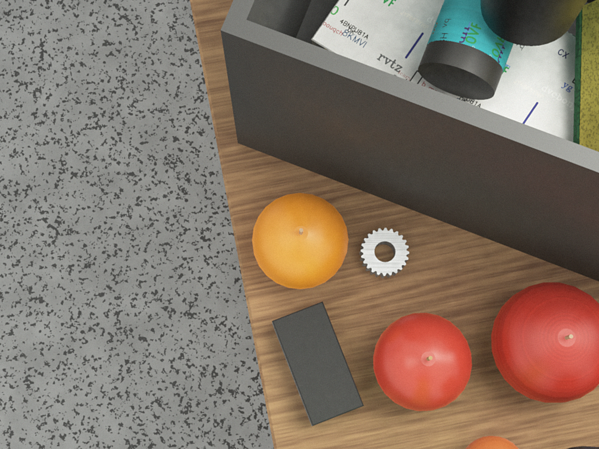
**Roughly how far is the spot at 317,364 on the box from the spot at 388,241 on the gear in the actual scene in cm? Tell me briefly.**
Straight line: 9.8 cm.

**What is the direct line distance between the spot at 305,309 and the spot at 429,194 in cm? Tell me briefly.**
~11.3 cm

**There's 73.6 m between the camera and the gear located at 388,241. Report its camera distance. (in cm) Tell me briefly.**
I think there's been a mix-up: it looks like 73.6 cm, not 73.6 m.

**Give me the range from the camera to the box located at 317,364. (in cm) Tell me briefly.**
Maybe 71.1 cm.

